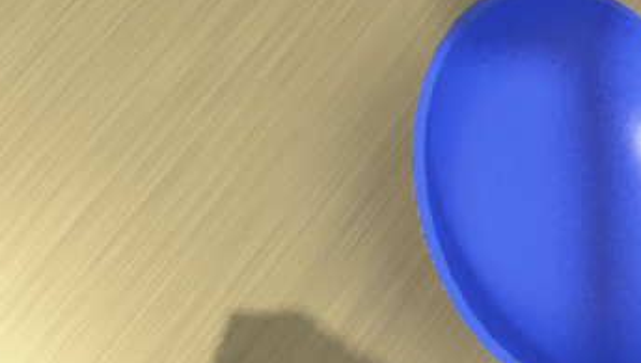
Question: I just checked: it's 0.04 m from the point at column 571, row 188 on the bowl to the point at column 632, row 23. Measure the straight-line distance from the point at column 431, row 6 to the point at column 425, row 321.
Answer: Around 0.07 m

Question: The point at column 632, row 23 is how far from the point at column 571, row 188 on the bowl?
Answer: 0.04 m

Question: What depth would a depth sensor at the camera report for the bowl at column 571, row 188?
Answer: Around 0.16 m

